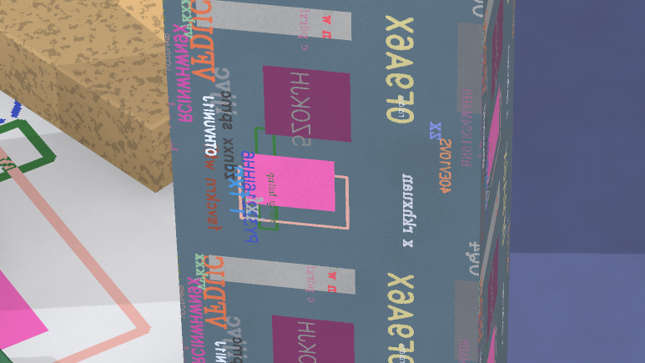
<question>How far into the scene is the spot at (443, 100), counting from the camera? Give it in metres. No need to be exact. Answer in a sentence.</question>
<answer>Along the camera's viewing axis, the spot at (443, 100) is 0.79 m out.</answer>
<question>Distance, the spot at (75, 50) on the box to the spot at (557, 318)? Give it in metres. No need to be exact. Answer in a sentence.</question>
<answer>The straight-line distance between the spot at (75, 50) on the box and the spot at (557, 318) is 1 m.</answer>
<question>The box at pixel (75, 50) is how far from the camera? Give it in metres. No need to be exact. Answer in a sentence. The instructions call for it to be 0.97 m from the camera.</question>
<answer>Along the camera's viewing axis, the box at pixel (75, 50) is 1.01 m out.</answer>
